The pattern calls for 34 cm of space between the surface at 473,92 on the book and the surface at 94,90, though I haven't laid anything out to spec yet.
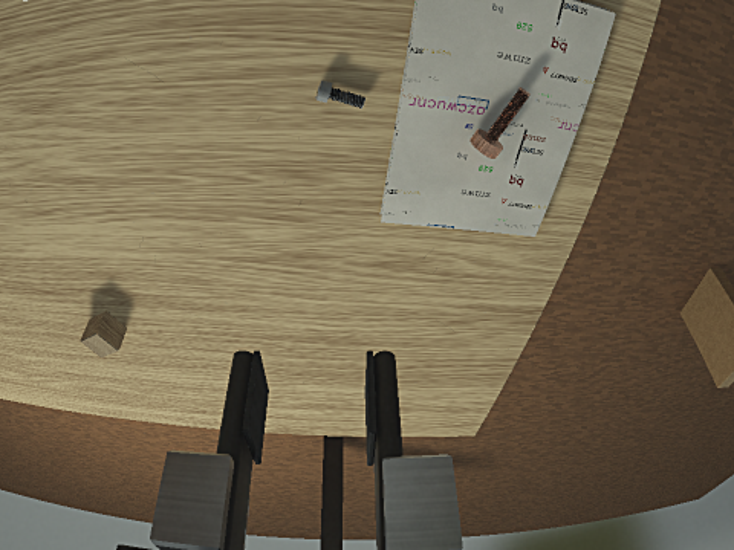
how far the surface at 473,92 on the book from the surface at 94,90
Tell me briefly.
I'd say 29.1 cm.
